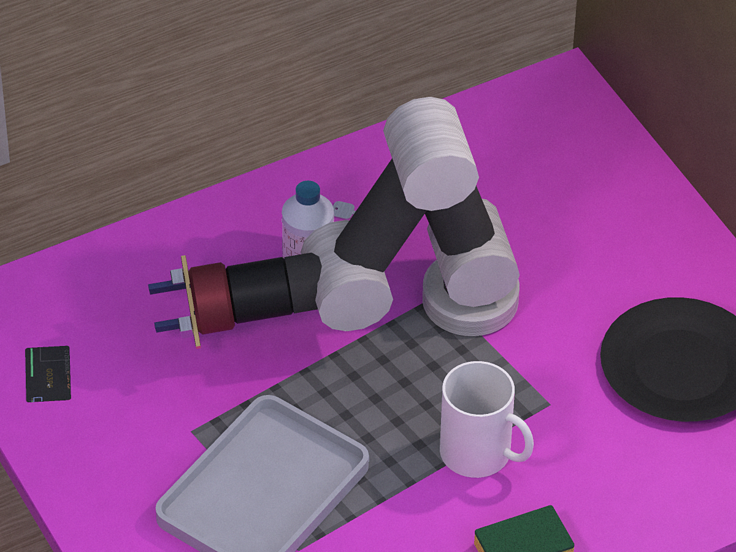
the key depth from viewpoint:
421 centimetres
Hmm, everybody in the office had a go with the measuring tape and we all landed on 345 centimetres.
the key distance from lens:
345 centimetres
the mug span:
11 centimetres
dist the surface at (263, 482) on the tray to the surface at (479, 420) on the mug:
22 centimetres
